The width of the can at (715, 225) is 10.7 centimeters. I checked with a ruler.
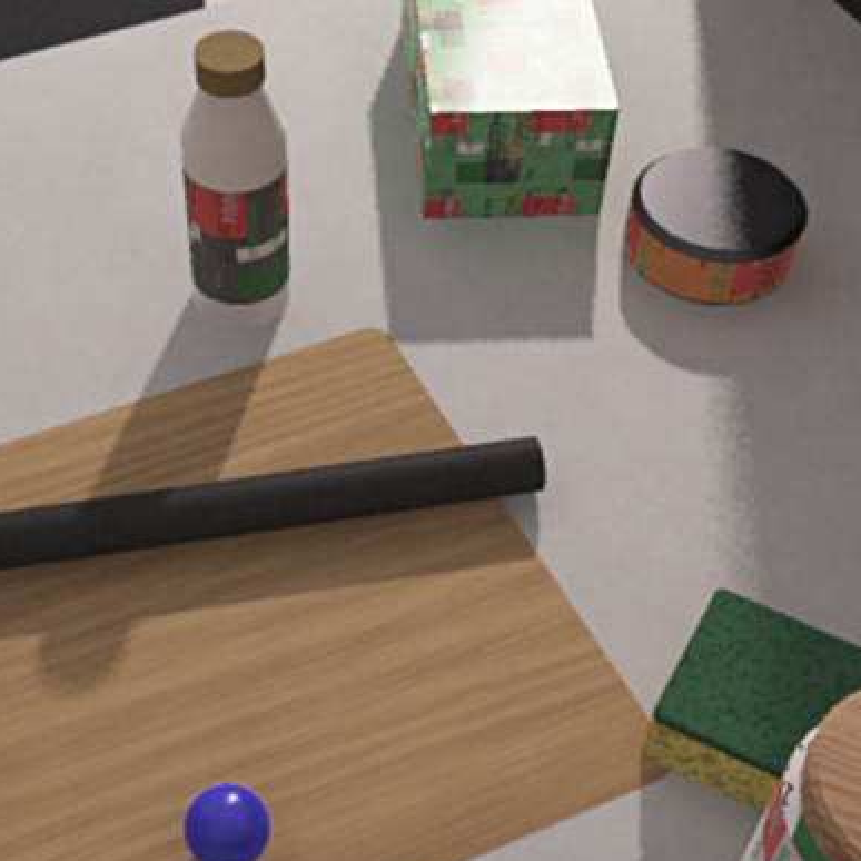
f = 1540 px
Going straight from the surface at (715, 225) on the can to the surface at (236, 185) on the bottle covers 31 centimeters.
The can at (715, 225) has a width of 10.7 centimeters.
